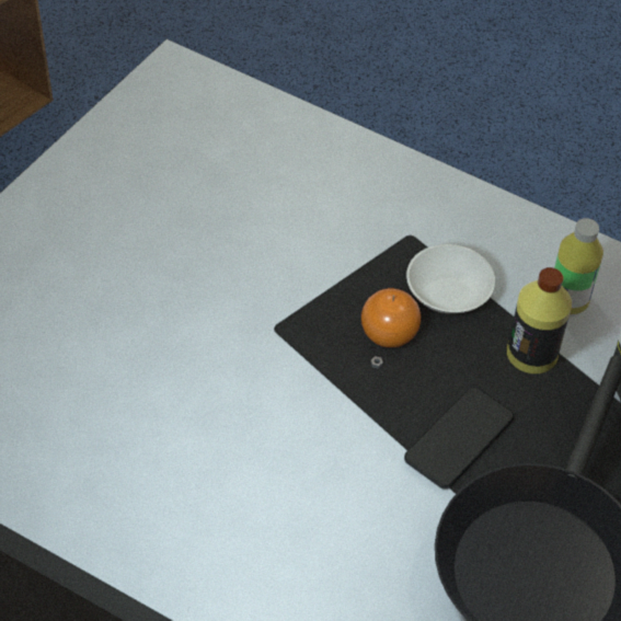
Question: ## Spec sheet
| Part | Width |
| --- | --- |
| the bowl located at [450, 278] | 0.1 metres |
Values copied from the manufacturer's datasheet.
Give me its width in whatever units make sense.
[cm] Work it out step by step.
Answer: Physical size = 10.0 cm (from the question)
No estimate is needed, so the answer is 10.0 cm.
